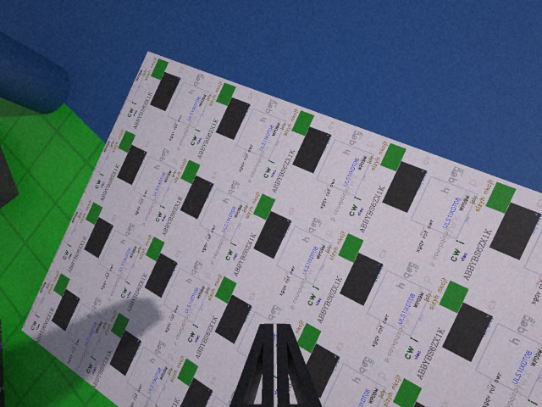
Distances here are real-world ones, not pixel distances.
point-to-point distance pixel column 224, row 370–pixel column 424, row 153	16.1 cm
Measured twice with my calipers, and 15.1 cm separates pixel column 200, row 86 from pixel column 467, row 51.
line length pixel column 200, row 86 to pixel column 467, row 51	15.1 cm
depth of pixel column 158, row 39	20.4 cm
